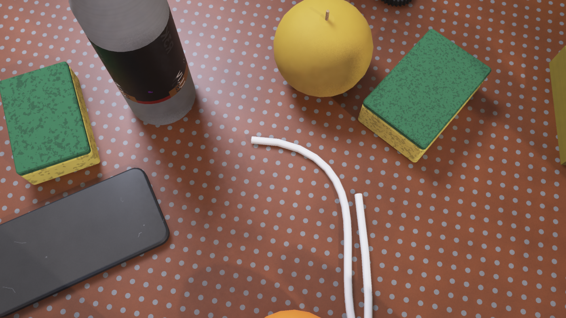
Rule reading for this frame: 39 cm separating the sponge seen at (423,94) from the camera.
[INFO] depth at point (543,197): 39.5 cm
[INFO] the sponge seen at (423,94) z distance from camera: 39 cm
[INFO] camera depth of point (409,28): 45.1 cm
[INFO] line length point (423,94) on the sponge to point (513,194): 10.6 cm
